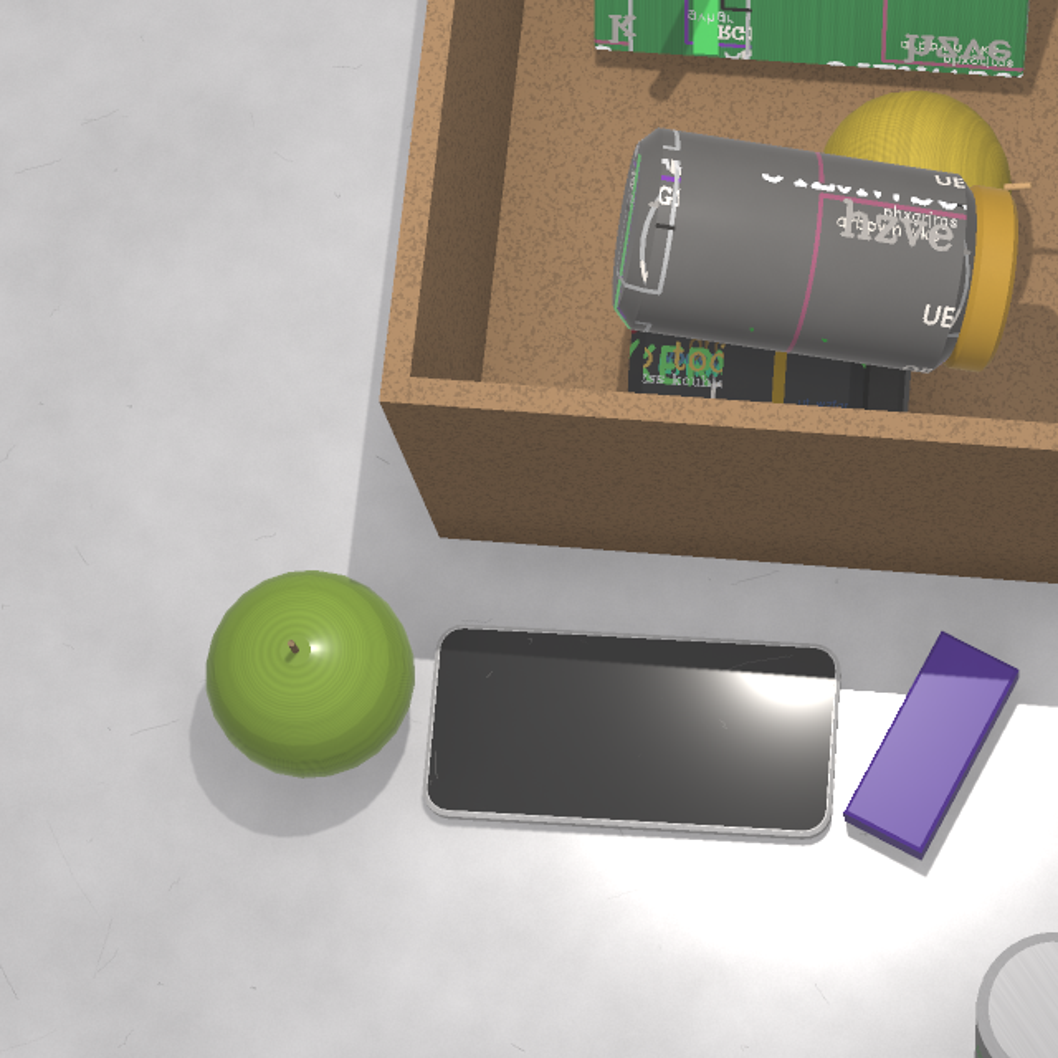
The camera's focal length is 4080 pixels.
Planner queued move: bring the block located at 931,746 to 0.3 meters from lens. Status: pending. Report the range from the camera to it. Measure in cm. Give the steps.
Real size ≈ 8.0 cm
Edges: (881, 838), (981, 650)
Apparent size = √((981 − 881)² + (838 − 650)²) = 213 px
Depth = focal length × real size ÷ apparent size = 4080 × 8.0 ÷ 213 = 153.2 cm
